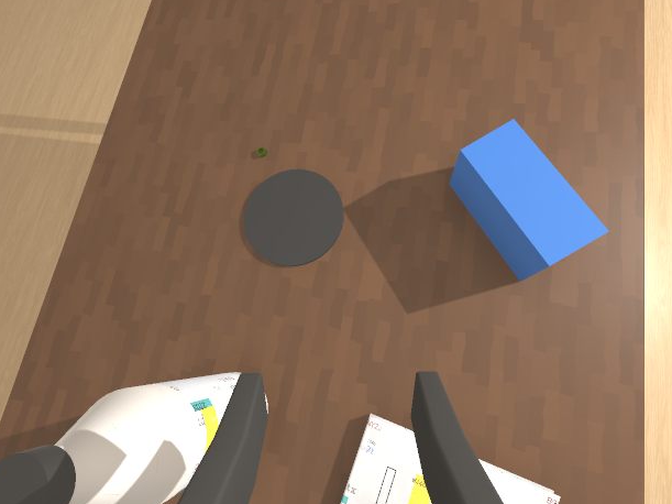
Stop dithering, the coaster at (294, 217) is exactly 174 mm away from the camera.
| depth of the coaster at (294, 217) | 174 mm. |
